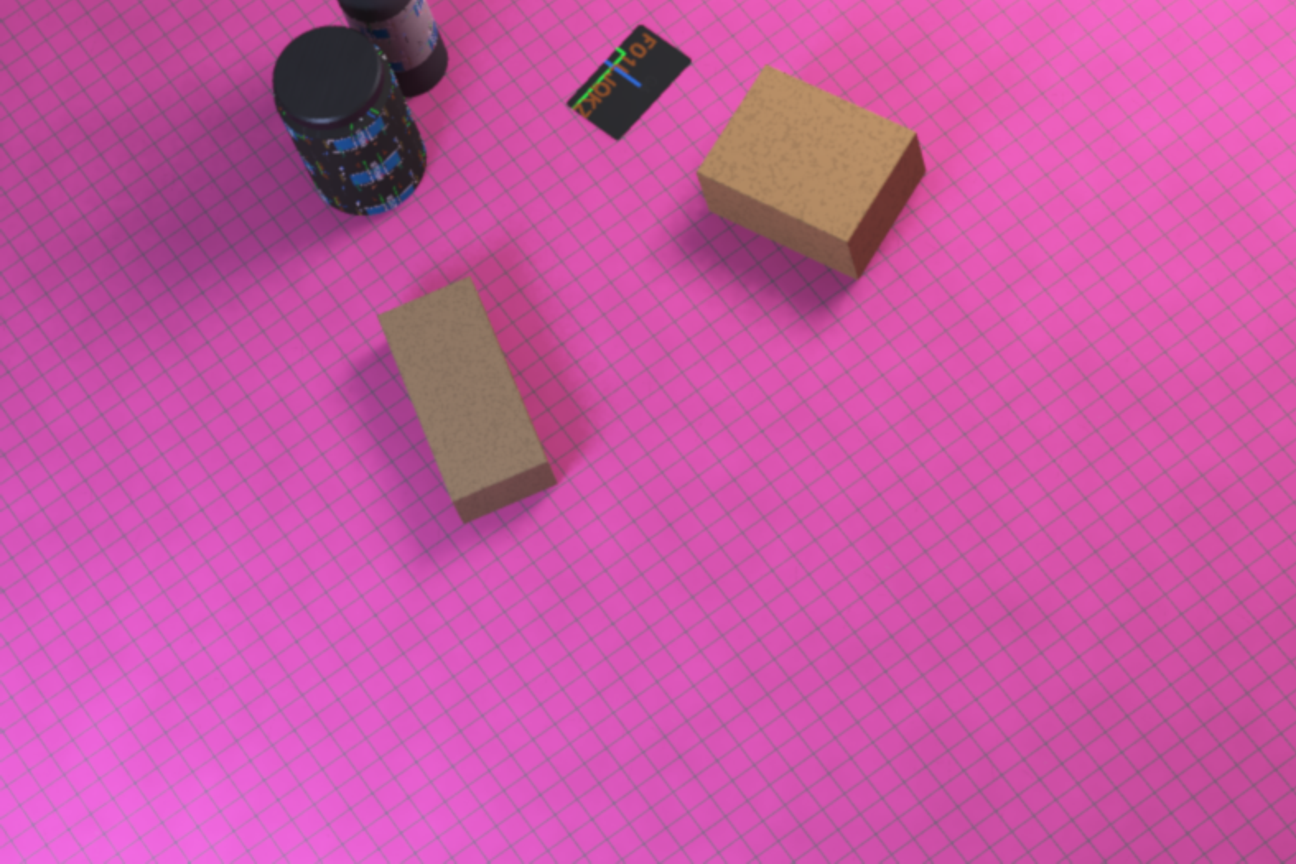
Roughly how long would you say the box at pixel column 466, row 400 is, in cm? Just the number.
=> 17
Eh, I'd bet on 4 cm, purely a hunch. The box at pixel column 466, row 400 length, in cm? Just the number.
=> 17
